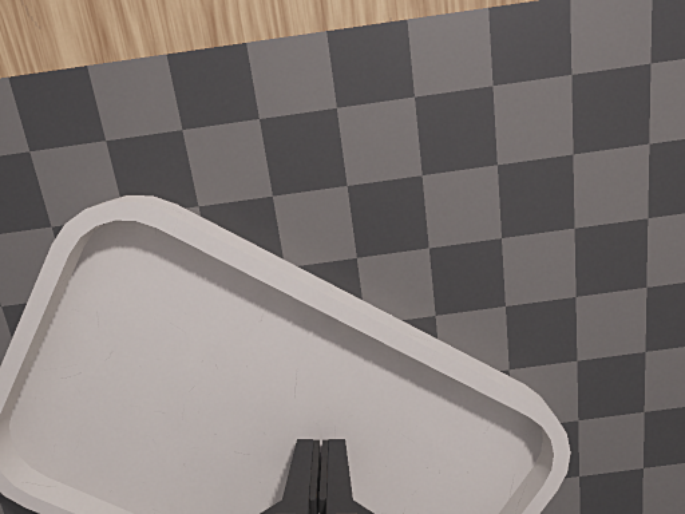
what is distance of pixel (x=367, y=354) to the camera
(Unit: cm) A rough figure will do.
~16 centimeters
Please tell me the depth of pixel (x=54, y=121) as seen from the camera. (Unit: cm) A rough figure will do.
~14 centimeters
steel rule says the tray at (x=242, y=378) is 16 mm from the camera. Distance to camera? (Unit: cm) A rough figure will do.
About 16 centimeters, going by the photo. Is 16 mm a typo?
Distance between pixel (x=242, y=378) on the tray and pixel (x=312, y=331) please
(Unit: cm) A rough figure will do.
~3 centimeters
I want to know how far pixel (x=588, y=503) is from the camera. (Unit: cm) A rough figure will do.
~18 centimeters
